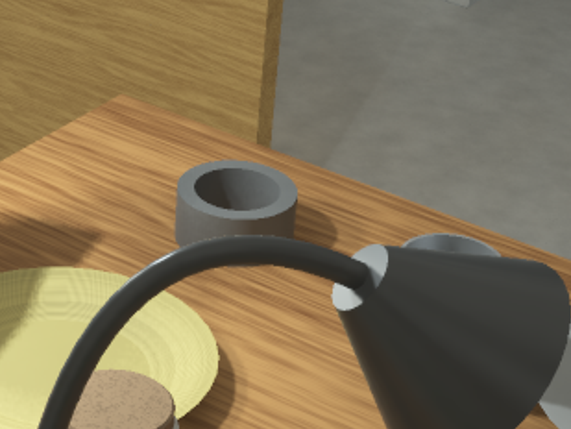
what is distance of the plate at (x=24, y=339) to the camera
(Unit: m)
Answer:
1.46
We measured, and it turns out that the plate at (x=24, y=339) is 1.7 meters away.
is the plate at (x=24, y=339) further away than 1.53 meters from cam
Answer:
Yes
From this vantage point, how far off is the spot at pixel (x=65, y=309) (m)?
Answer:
1.74
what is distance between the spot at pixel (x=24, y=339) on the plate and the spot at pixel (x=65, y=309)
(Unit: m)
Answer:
0.06
